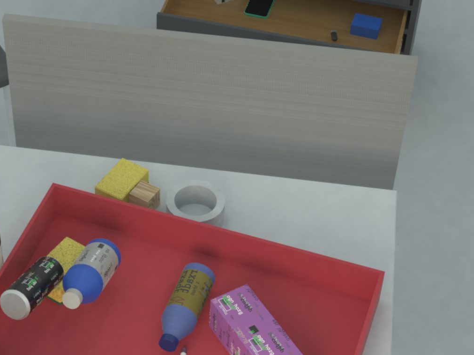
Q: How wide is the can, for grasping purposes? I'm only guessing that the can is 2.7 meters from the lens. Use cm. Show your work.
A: Distance ~ 195.1 cm
Opposite edges: (20, 276), (43, 299)
Size in the image = sqrt((43 - 20)**2 + (299 - 276)**2) = 33 px
Focal length ~ 1220 px
Actual size = distance * size in the image / focal length = 195.1 * 33 / 1220 = 5.3 cm
